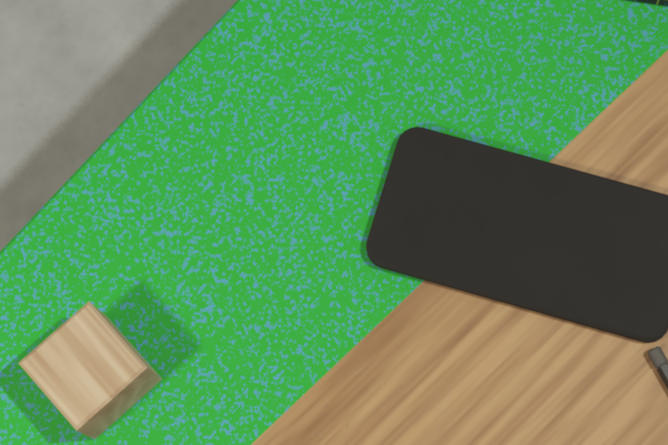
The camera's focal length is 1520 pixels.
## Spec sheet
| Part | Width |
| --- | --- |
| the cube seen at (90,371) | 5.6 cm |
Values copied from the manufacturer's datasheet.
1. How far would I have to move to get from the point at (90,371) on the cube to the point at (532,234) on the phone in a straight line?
28.5 cm
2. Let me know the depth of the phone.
96.7 cm
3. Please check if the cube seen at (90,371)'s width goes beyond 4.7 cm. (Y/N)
Y
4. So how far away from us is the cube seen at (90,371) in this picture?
90.1 cm
